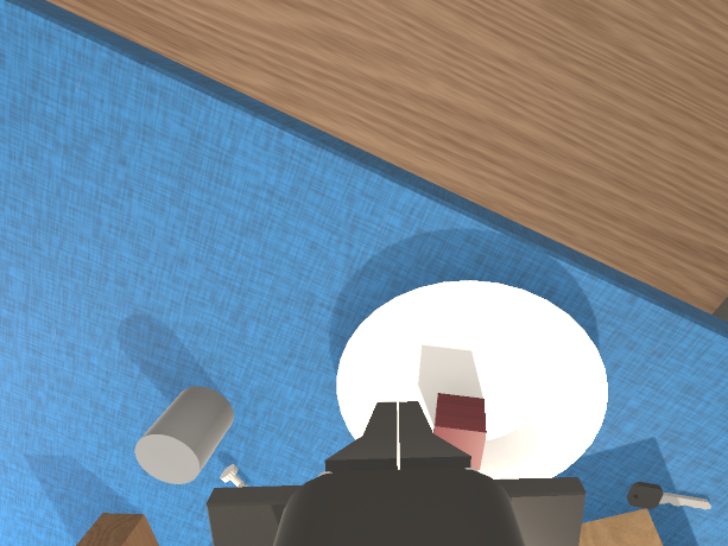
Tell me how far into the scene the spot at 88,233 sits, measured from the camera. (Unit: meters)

Around 0.279 m.

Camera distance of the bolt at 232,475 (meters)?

Around 0.329 m.

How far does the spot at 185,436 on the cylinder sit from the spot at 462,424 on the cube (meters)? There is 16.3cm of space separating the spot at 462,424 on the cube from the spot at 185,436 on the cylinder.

0.163 m.

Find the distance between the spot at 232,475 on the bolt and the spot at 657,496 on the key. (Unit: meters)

Around 0.29 m.

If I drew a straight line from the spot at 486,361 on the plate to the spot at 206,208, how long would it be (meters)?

Around 0.181 m.

